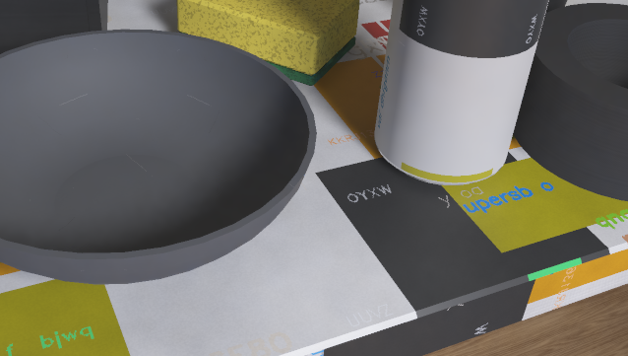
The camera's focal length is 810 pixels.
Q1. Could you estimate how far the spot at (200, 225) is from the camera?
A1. 340 mm or so.

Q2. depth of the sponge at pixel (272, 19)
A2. Looks like 432 mm.

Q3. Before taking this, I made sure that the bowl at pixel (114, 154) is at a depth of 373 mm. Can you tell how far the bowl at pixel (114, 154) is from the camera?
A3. It's 373 mm, as stated.

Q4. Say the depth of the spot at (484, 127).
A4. 355 mm.

